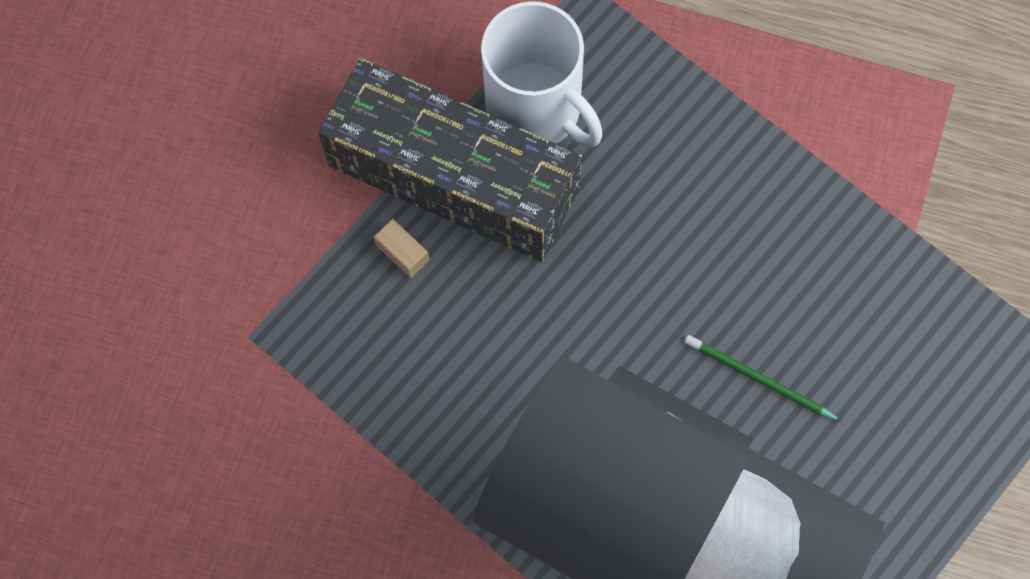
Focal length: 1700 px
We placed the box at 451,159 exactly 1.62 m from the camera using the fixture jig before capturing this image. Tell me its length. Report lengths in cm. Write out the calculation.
Distance = 162.0 cm (given)
Edges: (333, 105), (567, 211)
Size in the image = √((567 − 333)² + (211 − 105)²) = 257 px
Actual size = distance × size in the image / focal length = 162.0 × 257 / 1700 = 24.5 cm
